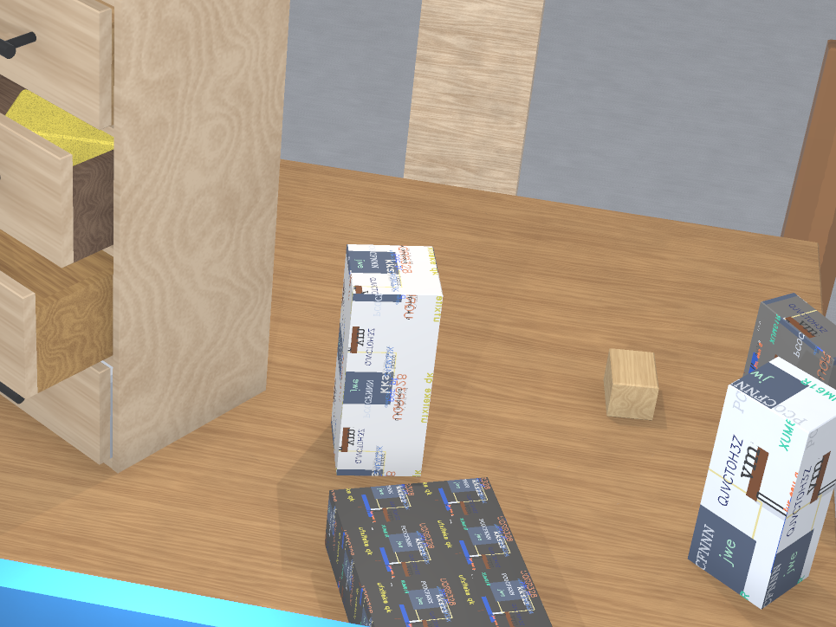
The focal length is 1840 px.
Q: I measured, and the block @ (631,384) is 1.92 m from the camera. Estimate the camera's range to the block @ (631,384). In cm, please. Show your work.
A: Distance = 192.0 cm (your figure)
No estimate is needed, so the answer is 192.0 cm.
